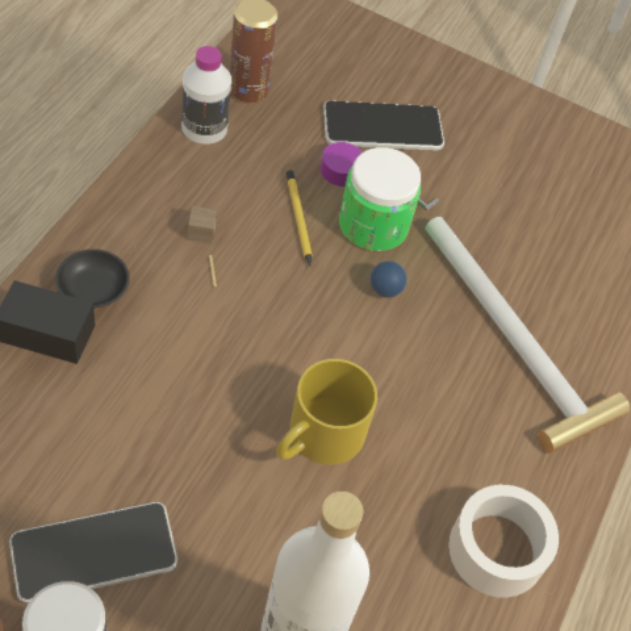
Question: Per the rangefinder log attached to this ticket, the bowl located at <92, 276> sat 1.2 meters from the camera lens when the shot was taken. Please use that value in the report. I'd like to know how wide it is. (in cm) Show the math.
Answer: Distance = 120.0 cm (your figure)
Edges: (62, 263), (125, 289)
Size in the image = √((125 - 62)² + (289 - 263)²) = 68 px
Focal length ≈ 1110 px
True size = distance · size in the image / focal length = 120.0 · 68 / 1110 = 7.4 cm
